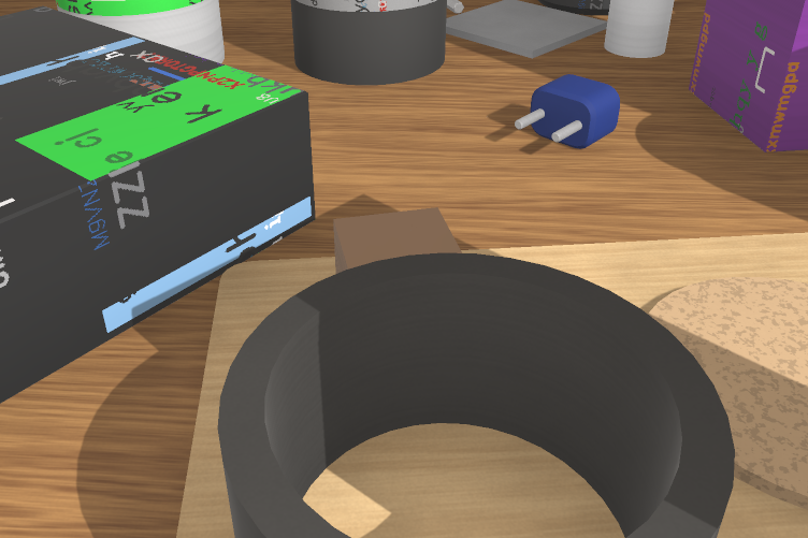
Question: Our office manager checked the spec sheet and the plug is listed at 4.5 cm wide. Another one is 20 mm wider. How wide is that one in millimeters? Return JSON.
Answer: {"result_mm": 65}

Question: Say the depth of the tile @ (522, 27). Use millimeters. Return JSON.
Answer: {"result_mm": 562}

